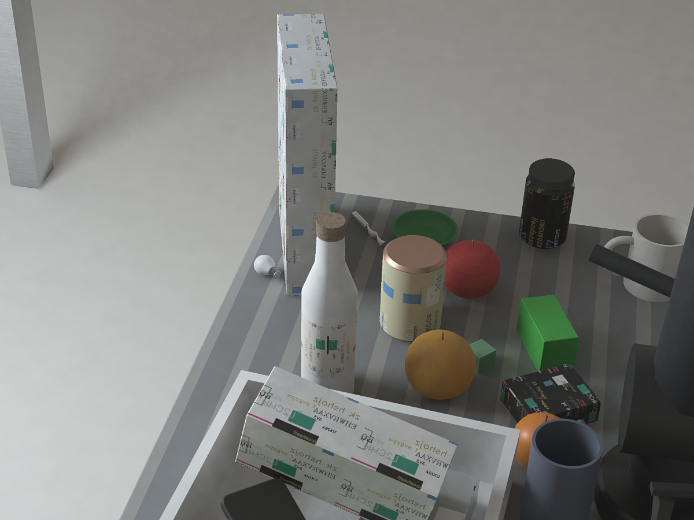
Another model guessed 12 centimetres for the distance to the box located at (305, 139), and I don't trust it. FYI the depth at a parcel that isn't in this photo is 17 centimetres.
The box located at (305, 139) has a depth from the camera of 139.9 centimetres.
